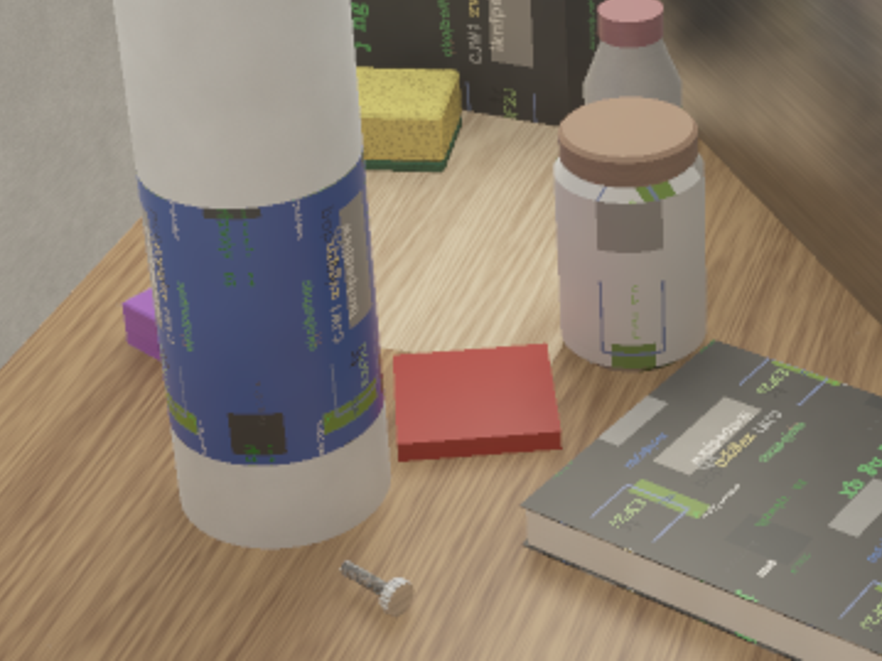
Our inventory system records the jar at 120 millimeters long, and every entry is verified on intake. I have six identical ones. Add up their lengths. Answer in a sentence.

Going by the figure you gave, it's 720 millimeters.

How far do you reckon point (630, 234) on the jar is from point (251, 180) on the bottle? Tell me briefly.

205 millimeters

